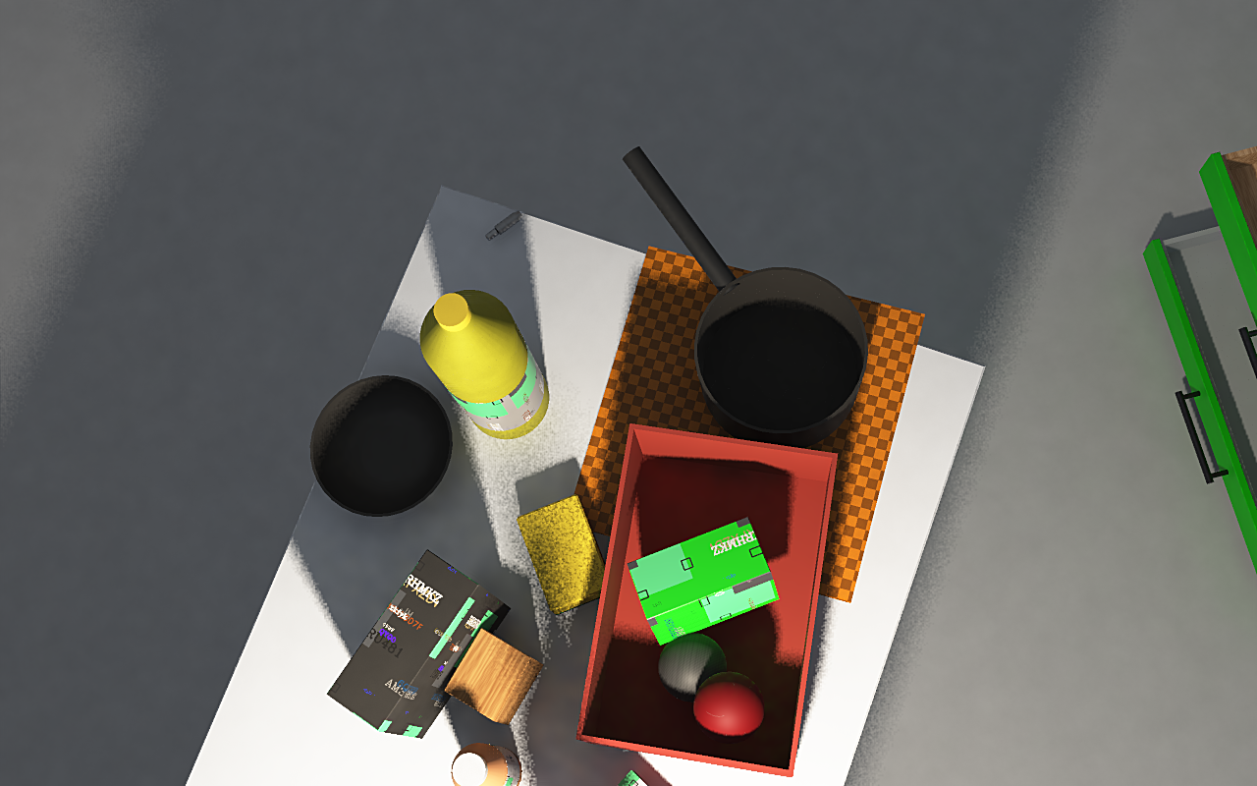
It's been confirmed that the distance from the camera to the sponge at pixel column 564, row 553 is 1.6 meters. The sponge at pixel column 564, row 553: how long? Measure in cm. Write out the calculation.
Depth ≈ 160.0 cm (given)
Opposite edges: (546, 505), (583, 603)
Apparent size = sqrt((583 - 546)^2 + (603 - 505)^2) = 105 px
Focal length ≈ 1560 px
Real size = depth * apparent size / focal length = 160.0 * 105 / 1560 = 10.8 cm
